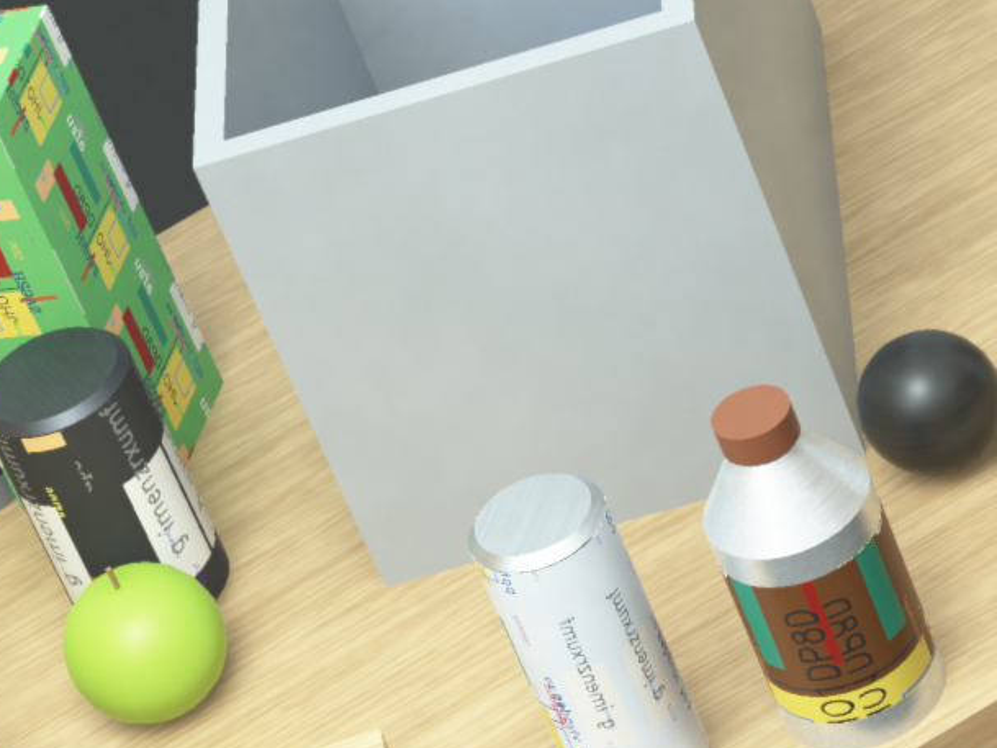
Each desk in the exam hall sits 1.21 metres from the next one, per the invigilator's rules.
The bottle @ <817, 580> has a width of 0.06 metres.
